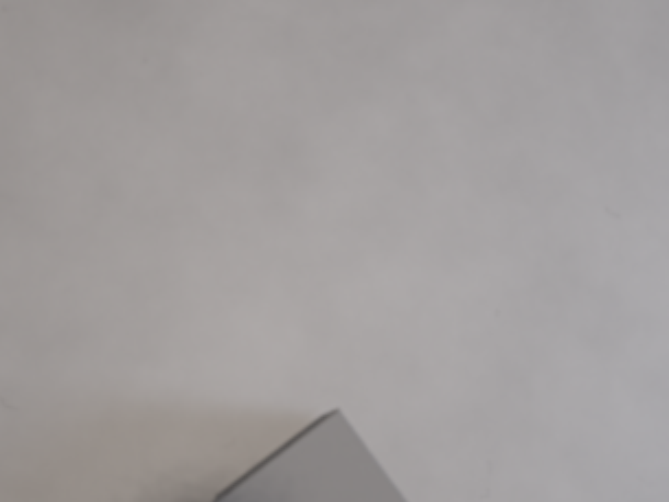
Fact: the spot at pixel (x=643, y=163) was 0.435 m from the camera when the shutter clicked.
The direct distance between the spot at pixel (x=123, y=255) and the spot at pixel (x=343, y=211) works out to 0.124 m.
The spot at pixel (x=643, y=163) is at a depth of 0.435 m.
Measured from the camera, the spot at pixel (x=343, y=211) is 0.4 m away.
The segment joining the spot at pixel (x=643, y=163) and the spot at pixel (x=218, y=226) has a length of 0.258 m.
